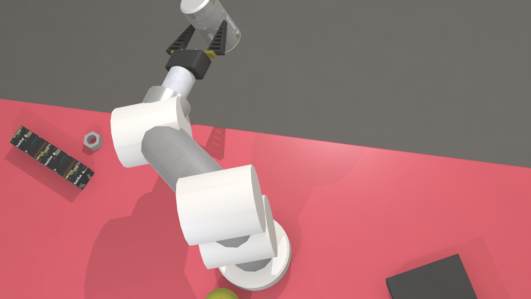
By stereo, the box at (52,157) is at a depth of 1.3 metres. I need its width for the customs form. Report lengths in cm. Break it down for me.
Depth = 130.0 cm (from the question)
Endpoints: (46, 166), (57, 148)
Size in pixels = √((57 - 46)² + (166 - 148)²) = 21 px
Focal length ≈ 720 px
Physical size = depth × size in pixels / focal length = 130.0 × 21 / 720 = 3.8 cm
